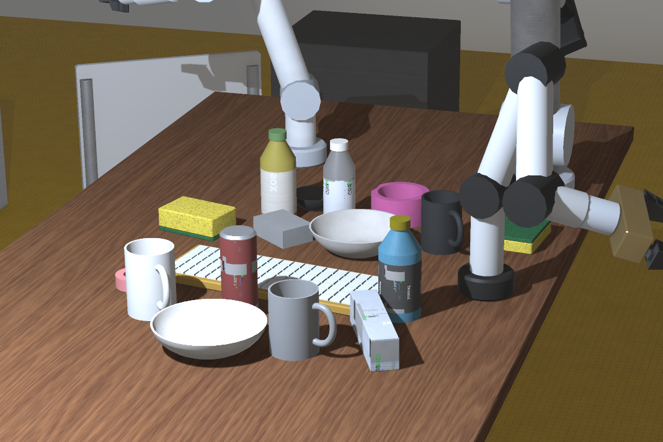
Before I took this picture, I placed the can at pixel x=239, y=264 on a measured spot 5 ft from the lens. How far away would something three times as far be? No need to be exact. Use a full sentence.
Going by the figure you gave, it's 15 ft.
